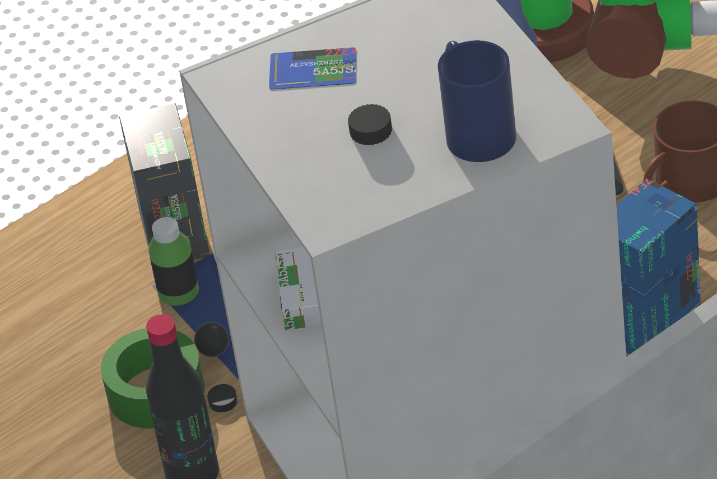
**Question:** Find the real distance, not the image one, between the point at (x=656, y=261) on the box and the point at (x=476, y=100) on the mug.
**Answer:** About 0.53 metres

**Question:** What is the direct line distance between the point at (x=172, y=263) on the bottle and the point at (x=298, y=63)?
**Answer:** About 0.52 metres

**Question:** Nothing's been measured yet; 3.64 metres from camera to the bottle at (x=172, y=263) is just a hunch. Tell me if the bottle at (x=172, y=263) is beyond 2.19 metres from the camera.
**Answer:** Yep

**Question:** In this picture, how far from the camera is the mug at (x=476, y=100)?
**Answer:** About 2.83 metres

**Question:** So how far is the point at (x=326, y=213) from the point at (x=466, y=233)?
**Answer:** About 0.14 metres

